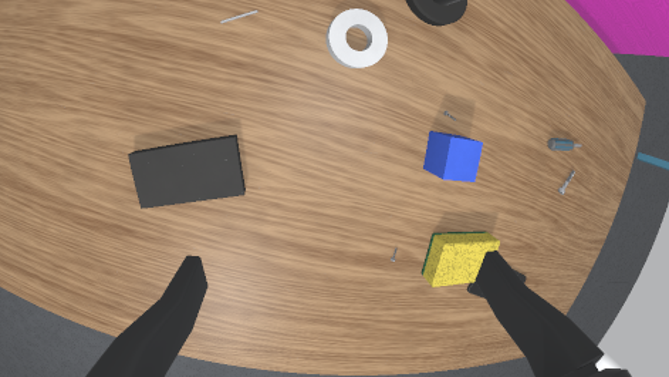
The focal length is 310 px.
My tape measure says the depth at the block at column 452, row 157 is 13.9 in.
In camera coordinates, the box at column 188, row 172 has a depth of 12.6 in.
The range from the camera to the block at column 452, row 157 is 13.9 in.
